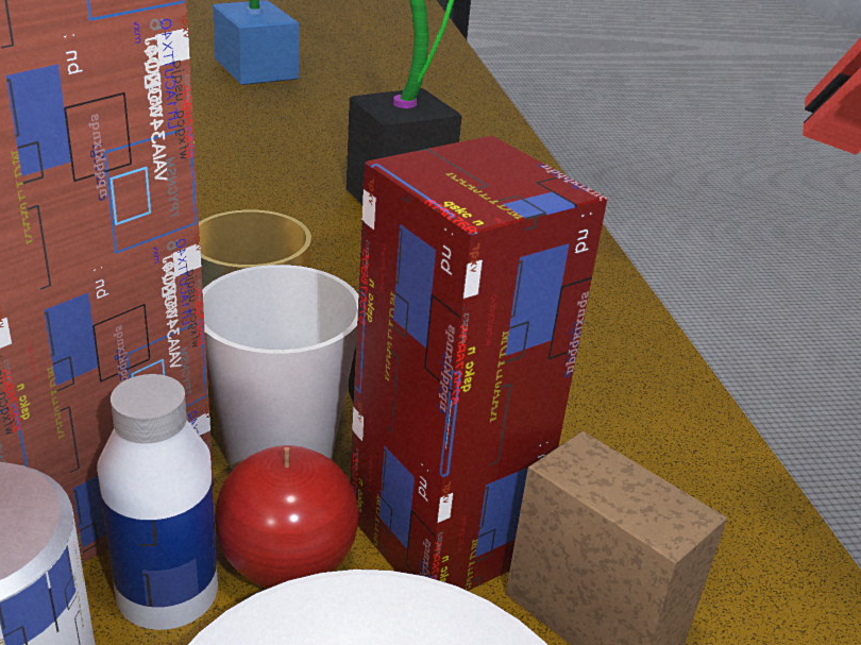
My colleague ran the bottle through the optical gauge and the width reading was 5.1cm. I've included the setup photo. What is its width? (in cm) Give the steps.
Real size = 5.1 cm (as stated)
So the width is 5.1 cm.
